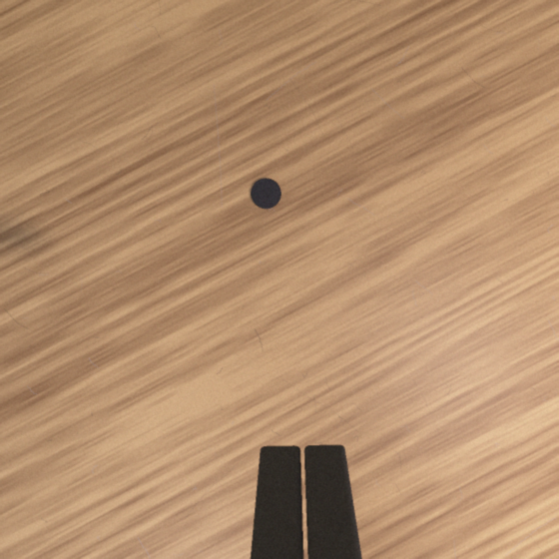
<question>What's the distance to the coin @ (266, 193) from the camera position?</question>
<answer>Roughly 0.3 m.</answer>
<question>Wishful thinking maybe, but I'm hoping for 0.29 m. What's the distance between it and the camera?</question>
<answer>Close to 0.3 m.</answer>
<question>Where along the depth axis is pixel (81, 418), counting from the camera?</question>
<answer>About 0.303 m.</answer>
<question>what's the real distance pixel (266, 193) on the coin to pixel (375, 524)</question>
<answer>They're about 0.224 m apart.</answer>
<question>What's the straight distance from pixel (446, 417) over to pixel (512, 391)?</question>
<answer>About 0.045 m apart.</answer>
